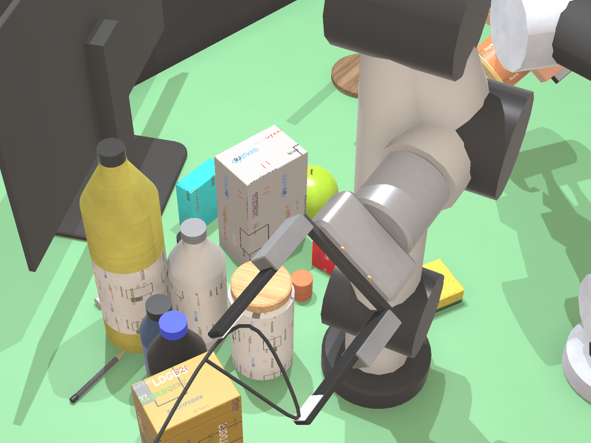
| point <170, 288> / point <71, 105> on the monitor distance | 259 millimetres |
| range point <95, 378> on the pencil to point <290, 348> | 241 millimetres |
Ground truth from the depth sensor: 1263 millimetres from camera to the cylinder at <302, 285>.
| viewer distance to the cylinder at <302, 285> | 1263 millimetres |
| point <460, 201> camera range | 1419 millimetres |
